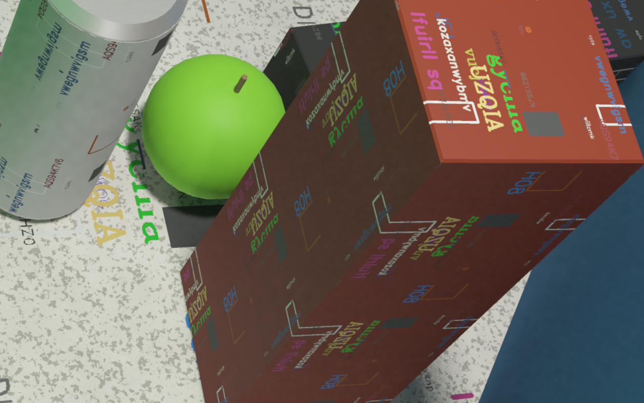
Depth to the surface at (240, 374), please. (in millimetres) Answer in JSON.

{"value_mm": 567}

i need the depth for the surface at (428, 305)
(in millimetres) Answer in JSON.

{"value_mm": 527}

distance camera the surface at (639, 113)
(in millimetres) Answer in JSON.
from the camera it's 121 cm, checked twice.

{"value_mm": 1210}

